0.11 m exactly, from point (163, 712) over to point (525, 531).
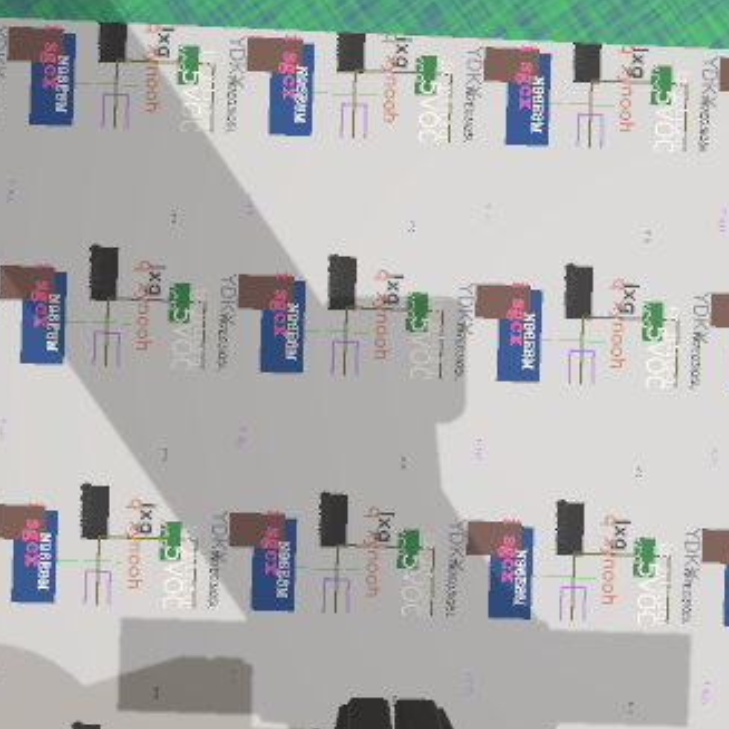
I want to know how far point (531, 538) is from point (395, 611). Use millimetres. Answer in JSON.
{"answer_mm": 42}
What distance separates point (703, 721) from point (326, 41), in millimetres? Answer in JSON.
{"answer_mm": 213}
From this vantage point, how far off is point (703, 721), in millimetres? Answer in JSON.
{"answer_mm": 254}
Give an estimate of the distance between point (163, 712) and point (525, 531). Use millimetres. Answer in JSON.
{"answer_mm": 110}
